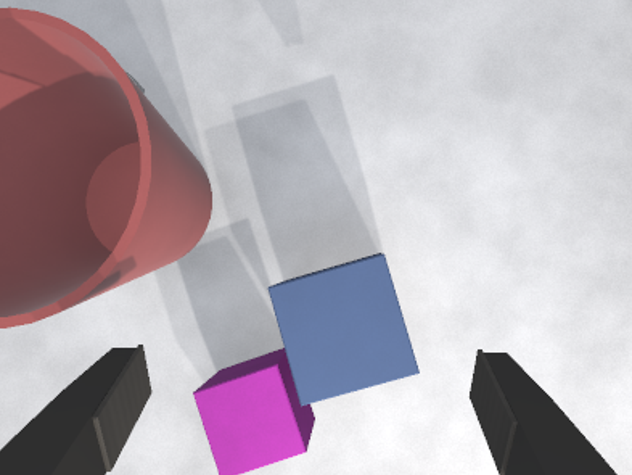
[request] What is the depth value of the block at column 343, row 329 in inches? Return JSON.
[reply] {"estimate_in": 6.3}
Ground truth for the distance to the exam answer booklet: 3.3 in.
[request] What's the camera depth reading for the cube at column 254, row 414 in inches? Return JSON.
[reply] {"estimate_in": 6.8}
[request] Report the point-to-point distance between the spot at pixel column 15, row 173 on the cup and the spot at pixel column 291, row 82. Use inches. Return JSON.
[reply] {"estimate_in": 4.8}
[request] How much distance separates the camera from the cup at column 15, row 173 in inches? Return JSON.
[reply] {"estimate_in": 7.1}
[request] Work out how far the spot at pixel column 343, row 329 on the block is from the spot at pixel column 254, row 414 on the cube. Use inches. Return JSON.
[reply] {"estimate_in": 2}
